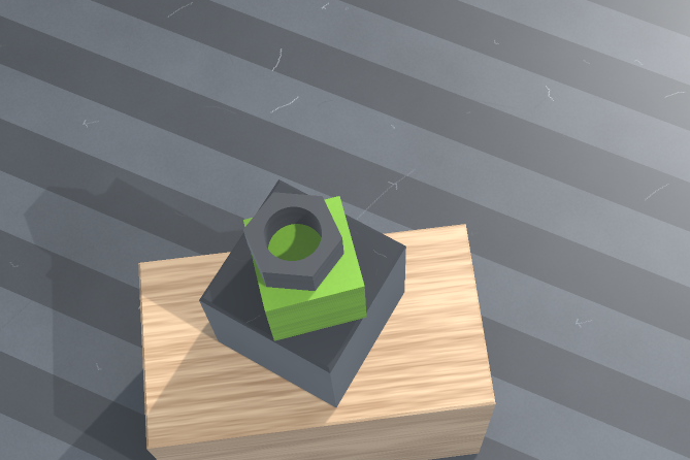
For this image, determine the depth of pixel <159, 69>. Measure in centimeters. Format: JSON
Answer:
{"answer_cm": 43.9}
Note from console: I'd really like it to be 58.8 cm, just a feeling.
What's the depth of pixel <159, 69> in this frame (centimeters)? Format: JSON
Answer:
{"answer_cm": 43.9}
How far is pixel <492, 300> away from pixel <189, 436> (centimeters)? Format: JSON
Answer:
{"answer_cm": 12.7}
